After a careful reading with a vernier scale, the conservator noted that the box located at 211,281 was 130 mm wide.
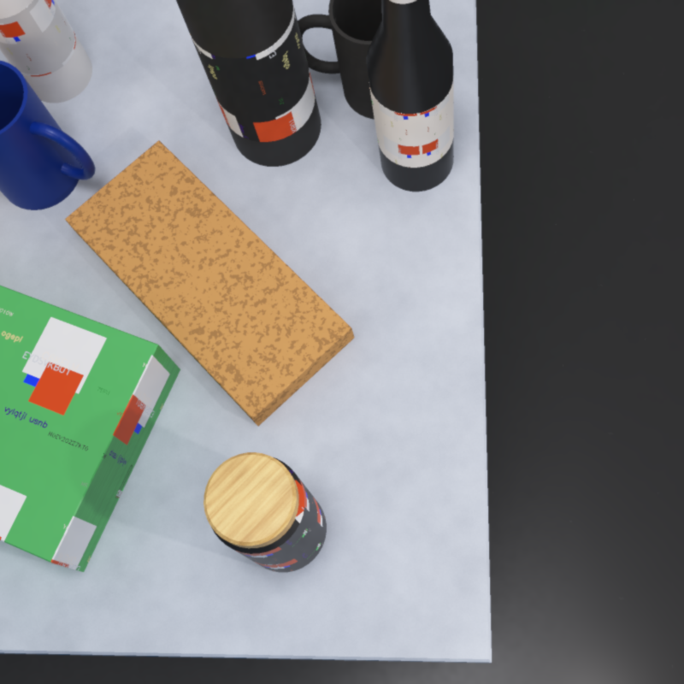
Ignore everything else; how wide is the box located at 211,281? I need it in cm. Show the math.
Real span = 13.0 cm (from the question)
There's nothing to calculate: the width is 13.0 cm.
